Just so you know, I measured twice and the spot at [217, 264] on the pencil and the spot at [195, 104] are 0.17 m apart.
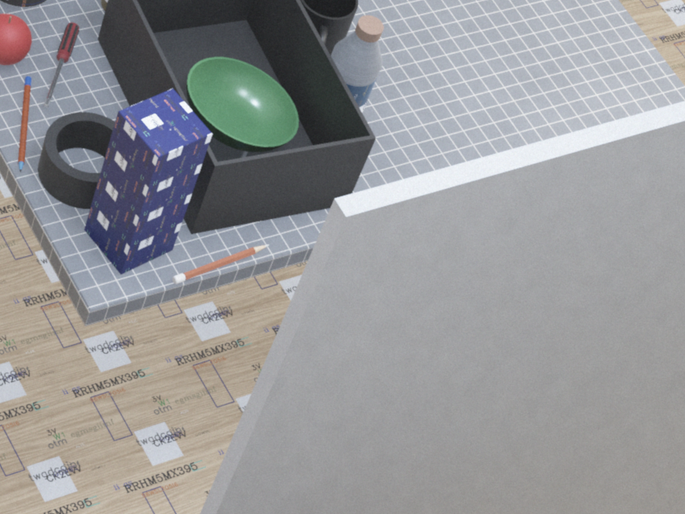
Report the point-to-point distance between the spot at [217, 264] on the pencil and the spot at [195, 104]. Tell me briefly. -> 0.17 m
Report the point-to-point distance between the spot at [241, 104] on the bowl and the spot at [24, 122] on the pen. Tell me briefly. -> I get 0.23 m.
